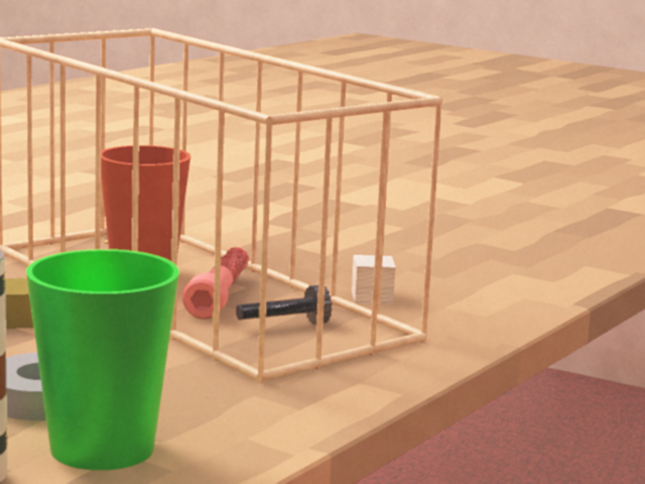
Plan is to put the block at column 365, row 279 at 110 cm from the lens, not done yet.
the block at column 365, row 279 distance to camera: 116.8 cm
